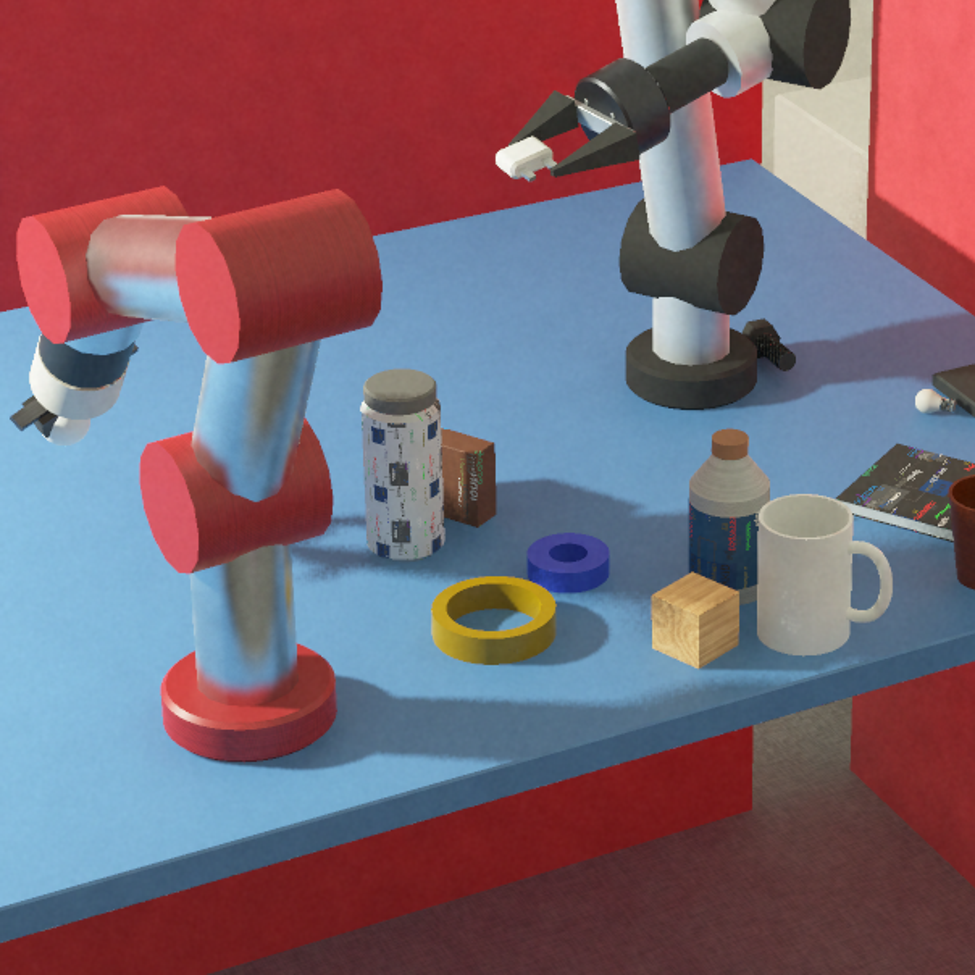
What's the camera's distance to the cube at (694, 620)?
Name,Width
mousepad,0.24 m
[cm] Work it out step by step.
Physical size ≈ 6.8 cm
Endpoints: (652, 620), (738, 620)
Size in the image = 738 - 652 = 86 px
Focal length ≈ 3390 px
Distance from the camera = focal length · physical size / size in the image = 3390 · 6.8 / 86 = 268.0 cm
